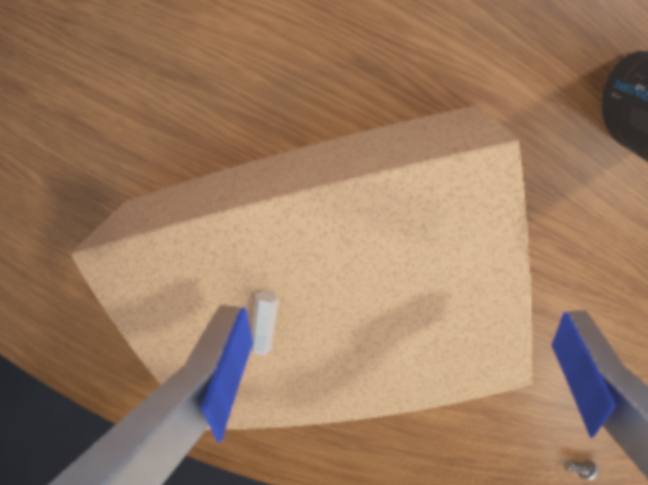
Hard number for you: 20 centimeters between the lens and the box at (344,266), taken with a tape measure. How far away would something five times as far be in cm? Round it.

100 centimeters

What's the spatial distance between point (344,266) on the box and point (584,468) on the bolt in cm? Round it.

approximately 51 centimeters

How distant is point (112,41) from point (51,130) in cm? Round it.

approximately 9 centimeters

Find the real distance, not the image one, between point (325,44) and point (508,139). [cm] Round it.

approximately 12 centimeters

